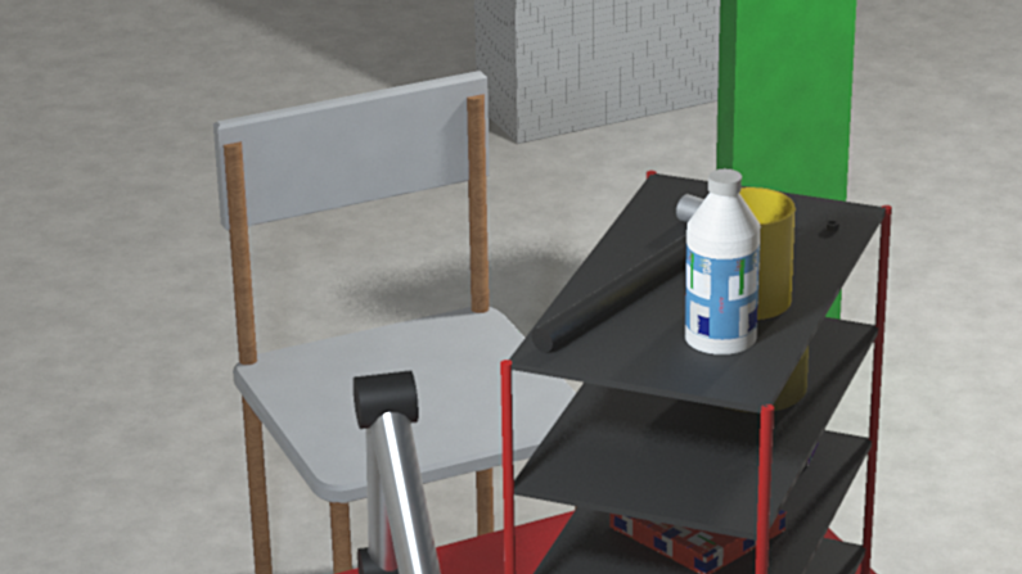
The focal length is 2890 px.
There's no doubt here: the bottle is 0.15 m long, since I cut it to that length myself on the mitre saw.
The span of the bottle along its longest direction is 0.15 m.
